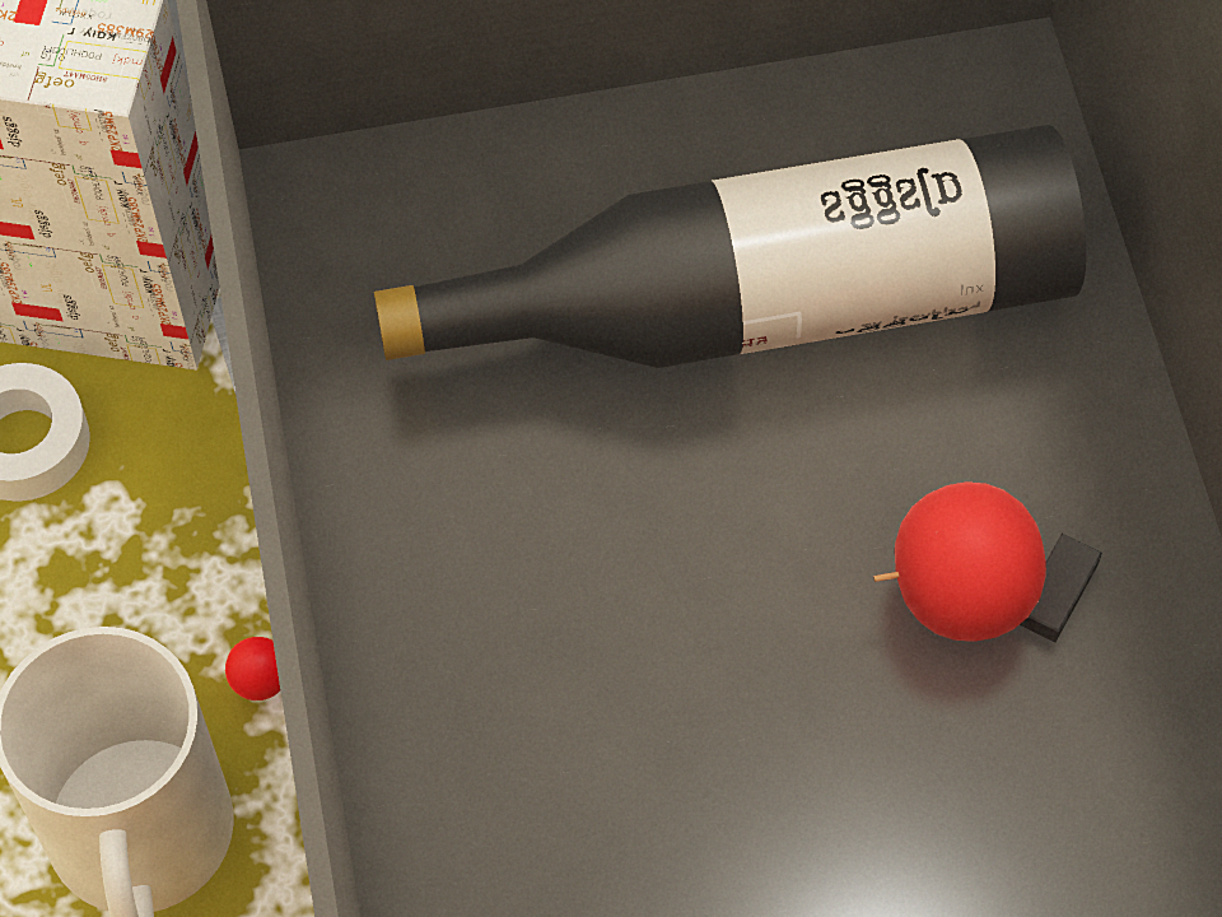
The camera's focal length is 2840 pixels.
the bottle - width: 7.5cm
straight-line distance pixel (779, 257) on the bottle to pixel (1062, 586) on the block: 18.1cm
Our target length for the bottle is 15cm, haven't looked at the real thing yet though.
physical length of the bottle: 30.2cm
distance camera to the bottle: 119.2cm
